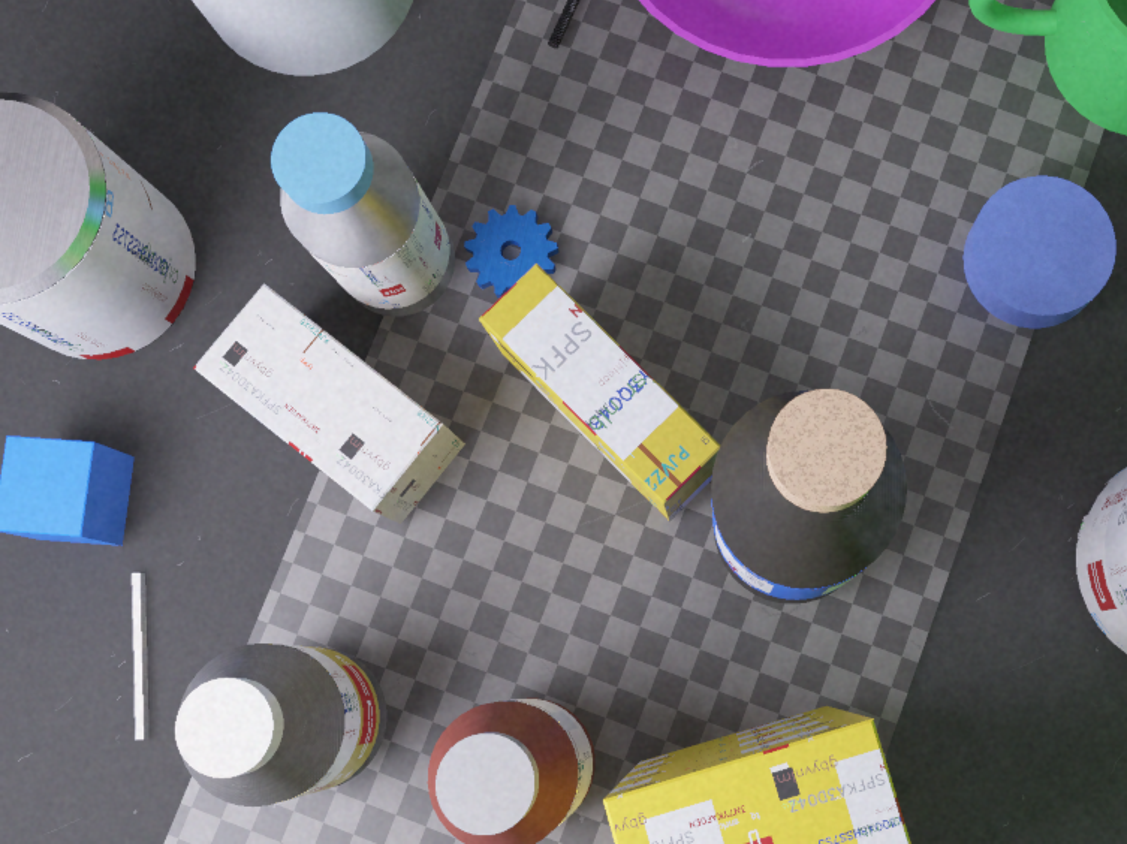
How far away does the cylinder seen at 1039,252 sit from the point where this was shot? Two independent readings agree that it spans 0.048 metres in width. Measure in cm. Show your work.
Actual span ≈ 4.8 cm (as stated)
Edge pixels: (984, 306), (1093, 197)
Span in pixels = √((1093 - 984)² + (306 - 197)²) = 154 px
Focal length ≈ 1740 px
Depth = focal length × actual span / span in pixels = 1740 × 4.8 / 154 = 54.2 cm
